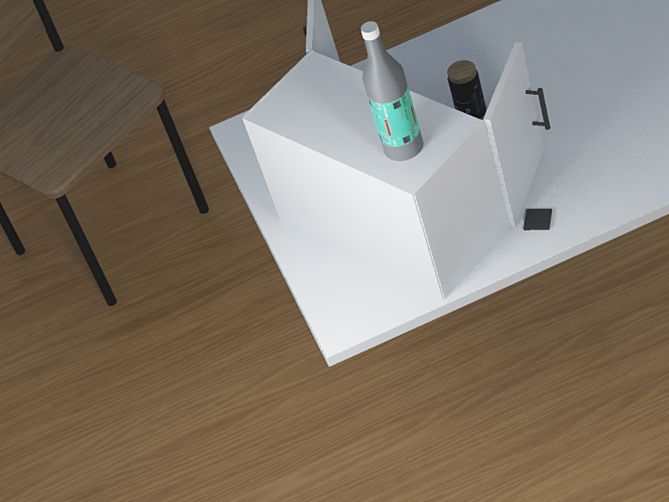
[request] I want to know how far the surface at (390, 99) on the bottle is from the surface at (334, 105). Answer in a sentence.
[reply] That's roughly 0.28 m.
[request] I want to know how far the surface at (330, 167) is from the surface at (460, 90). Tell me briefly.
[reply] About 0.45 m.
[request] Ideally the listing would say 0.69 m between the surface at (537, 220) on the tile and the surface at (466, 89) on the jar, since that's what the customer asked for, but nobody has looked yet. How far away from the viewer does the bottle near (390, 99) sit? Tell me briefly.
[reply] Depth: 3.37 m.
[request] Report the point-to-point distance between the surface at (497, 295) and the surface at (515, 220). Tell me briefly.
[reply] 1.08 m
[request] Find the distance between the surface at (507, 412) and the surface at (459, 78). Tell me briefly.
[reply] 1.02 m
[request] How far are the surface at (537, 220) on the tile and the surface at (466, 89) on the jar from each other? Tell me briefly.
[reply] Approximately 0.34 m.
